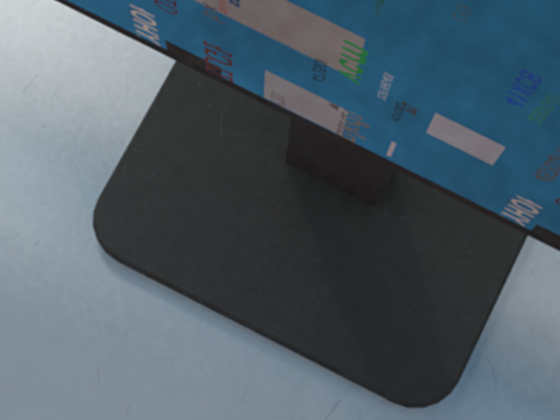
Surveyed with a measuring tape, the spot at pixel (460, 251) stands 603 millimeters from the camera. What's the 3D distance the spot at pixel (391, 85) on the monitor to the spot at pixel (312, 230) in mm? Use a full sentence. The direct distance between the spot at pixel (391, 85) on the monitor and the spot at pixel (312, 230) works out to 192 millimeters.
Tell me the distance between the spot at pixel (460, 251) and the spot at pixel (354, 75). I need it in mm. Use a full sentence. The Euclidean distance from the spot at pixel (460, 251) to the spot at pixel (354, 75) measures 198 millimeters.
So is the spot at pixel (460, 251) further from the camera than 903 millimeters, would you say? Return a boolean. False
